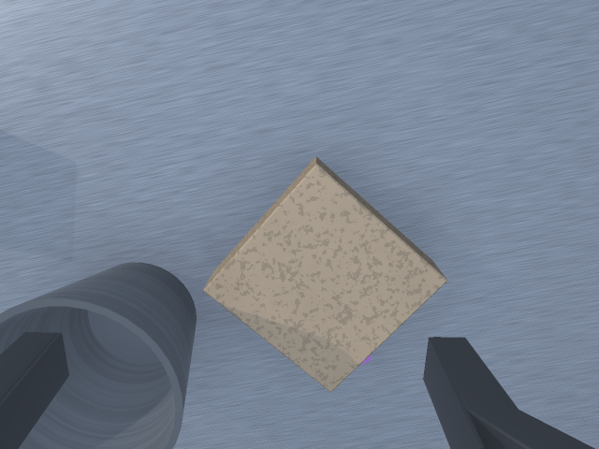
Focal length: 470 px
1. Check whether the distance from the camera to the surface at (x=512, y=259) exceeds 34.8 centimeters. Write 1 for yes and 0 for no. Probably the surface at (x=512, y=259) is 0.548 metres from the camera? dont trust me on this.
0
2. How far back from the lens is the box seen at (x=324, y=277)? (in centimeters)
21.7
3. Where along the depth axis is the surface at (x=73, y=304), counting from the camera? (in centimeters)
17.2
